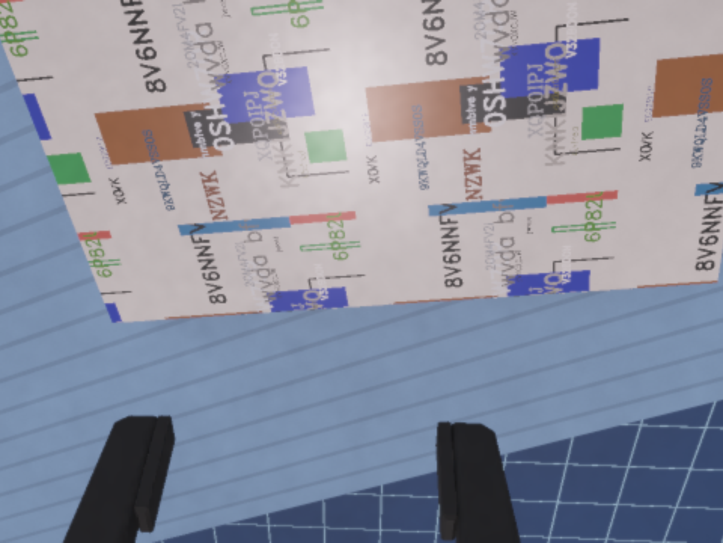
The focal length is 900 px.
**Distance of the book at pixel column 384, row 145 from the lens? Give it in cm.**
22.2

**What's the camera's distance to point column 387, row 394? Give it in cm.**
31.3

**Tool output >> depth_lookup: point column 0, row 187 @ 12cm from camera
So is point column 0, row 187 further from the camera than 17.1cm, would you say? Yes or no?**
no

